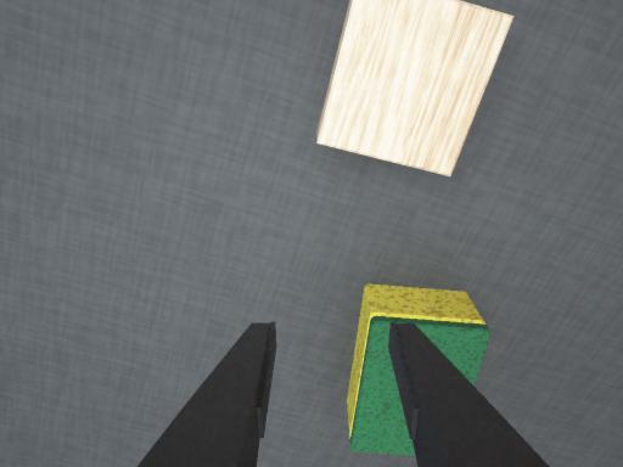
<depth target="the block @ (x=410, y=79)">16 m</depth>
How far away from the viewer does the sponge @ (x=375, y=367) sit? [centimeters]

About 20.3 cm.

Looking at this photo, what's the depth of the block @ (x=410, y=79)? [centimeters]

It looks closer to 15.6 cm, so I'd double-check that 16 m.

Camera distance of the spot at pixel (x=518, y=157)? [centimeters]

About 19.7 cm.

